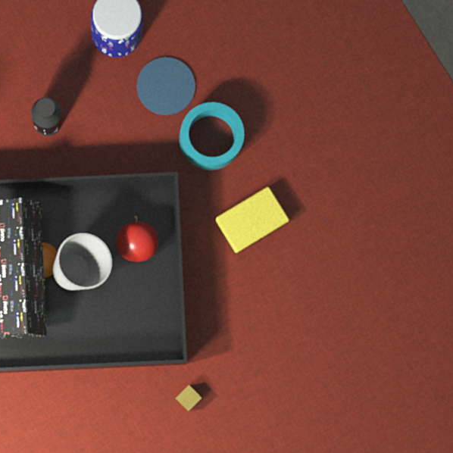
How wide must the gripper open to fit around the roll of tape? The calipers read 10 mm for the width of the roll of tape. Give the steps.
10 mm can't be right, so I'll go by the picture.
Depth ≈ 265.6 cm
Endpoints: (179, 135), (243, 135)
Apparent size = 243 - 179 = 64 px
Focal length ≈ 1670 px
Real size = depth × apparent size / focal length = 265.6 × 64 / 1670 = 10.2 cm
